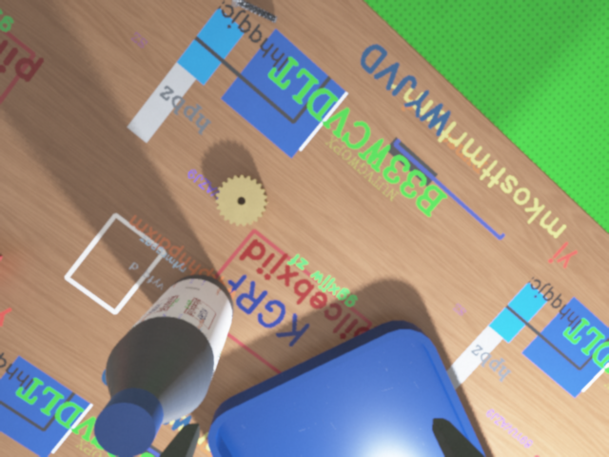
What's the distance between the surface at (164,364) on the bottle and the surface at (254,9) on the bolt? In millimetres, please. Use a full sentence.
The Euclidean distance from the surface at (164,364) on the bottle to the surface at (254,9) on the bolt measures 277 millimeters.
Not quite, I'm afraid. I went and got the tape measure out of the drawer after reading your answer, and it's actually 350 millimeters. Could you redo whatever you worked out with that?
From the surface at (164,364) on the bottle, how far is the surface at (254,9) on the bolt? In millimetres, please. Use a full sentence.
Going straight from the surface at (164,364) on the bottle to the surface at (254,9) on the bolt covers 350 millimeters.
